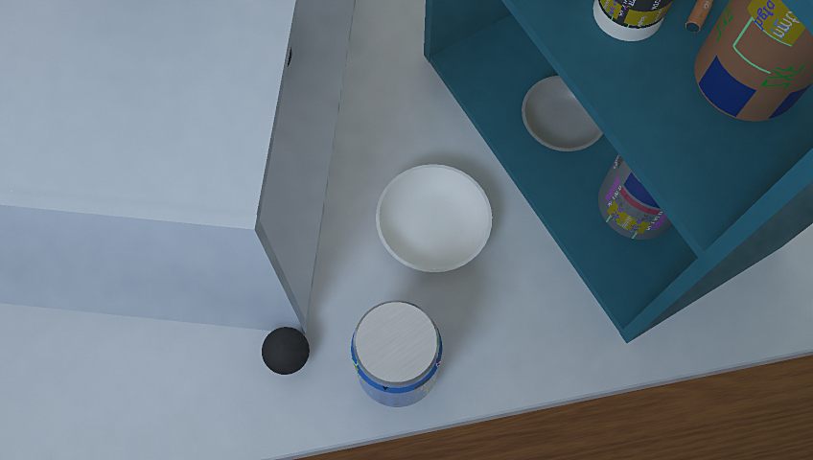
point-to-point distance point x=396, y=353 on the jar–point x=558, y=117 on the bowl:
29.7 cm
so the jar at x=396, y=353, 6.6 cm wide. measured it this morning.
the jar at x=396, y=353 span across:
6.6 cm
